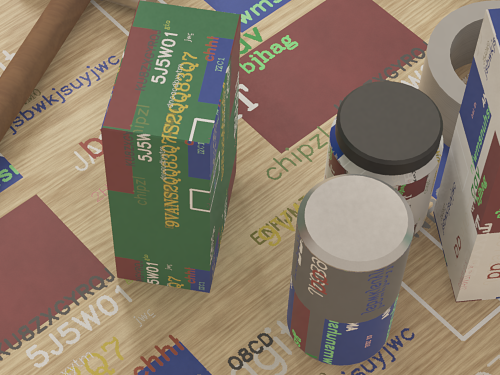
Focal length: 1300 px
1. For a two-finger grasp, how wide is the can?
Somewhere near 64 mm.
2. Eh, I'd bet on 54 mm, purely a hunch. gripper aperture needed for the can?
It measures about 64 mm.
